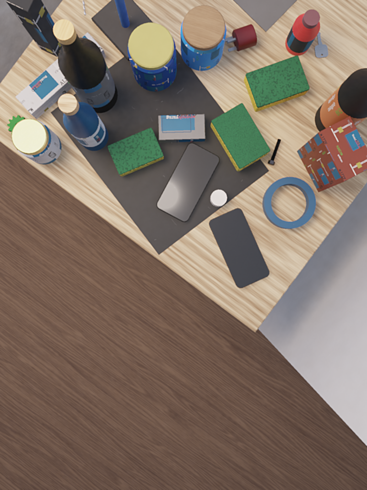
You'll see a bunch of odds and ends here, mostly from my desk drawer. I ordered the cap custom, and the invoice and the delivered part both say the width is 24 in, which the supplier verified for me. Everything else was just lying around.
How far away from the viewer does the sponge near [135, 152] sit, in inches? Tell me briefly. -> 38.6 in.
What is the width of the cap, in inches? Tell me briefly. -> 24 in can't be right. It looks like about 1.2 in.
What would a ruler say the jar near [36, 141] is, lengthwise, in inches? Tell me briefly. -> That's around 4.3 in.
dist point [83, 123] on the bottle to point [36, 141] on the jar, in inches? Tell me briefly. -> Around 4.7 in.
